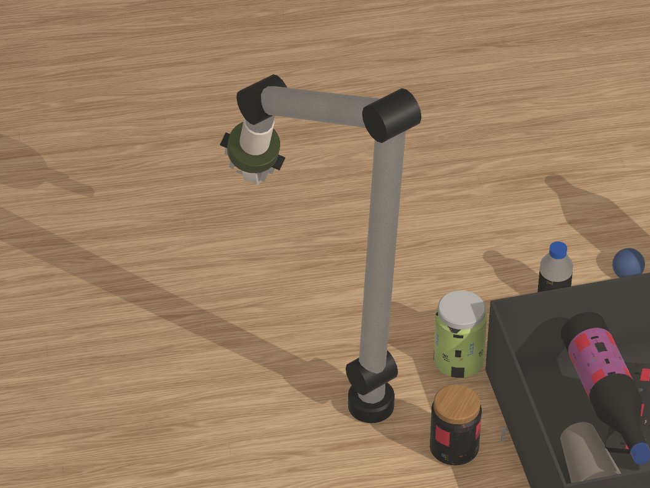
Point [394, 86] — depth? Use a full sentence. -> Measured from the camera, point [394, 86] is 4.36 meters away.
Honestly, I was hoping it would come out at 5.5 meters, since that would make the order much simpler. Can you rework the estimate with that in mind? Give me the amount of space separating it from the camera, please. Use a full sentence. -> Point [394, 86] has a depth from the camera of 4.36 meters.
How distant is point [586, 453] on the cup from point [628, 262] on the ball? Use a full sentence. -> The vector from point [628, 262] on the ball to point [586, 453] on the cup has a length of 0.47 meters.
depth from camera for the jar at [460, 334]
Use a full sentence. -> The jar at [460, 334] is at a depth of 3.76 meters.
